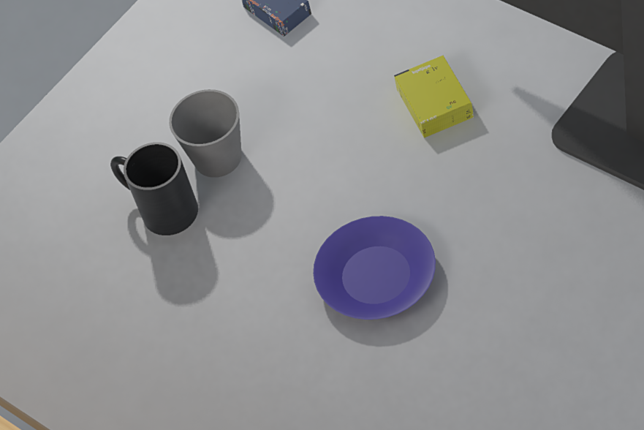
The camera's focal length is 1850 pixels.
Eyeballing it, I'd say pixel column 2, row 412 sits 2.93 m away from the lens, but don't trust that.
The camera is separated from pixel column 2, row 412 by 3.04 m.
